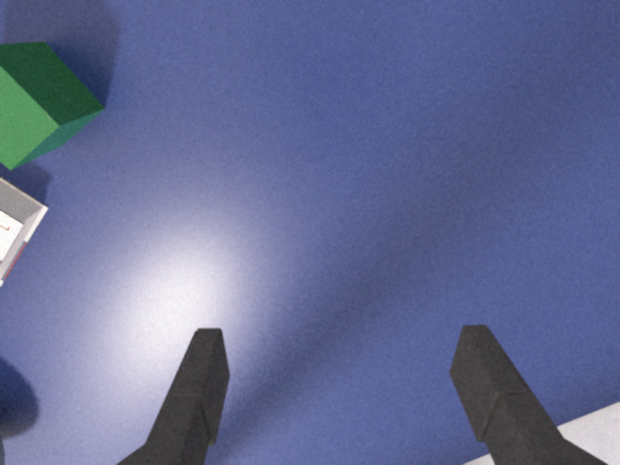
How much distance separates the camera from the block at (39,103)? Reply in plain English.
The block at (39,103) sits 5.8 inches from the camera.
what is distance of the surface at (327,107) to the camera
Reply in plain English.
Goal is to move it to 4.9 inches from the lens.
Along the camera's viewing axis, the surface at (327,107) is 7 inches out.
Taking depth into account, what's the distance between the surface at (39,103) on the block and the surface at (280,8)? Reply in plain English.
Taking depth into account, the surface at (39,103) on the block and the surface at (280,8) are 4.3 inches apart.
